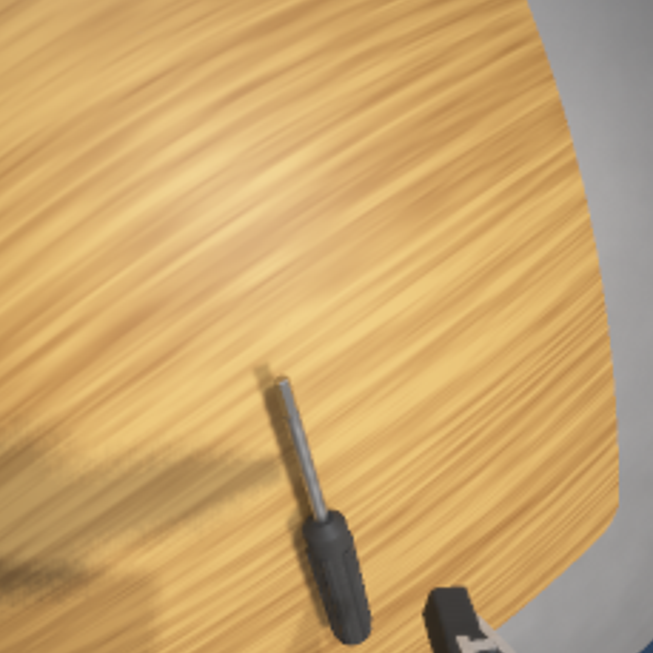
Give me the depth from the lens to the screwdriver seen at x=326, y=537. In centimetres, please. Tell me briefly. Maybe 14.5 cm.
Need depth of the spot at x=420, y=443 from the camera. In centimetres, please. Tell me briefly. The depth is 16.6 cm.
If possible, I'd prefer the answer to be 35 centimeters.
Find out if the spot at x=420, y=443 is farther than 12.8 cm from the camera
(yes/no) Yes
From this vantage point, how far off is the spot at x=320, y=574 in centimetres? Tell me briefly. 15.3 cm.
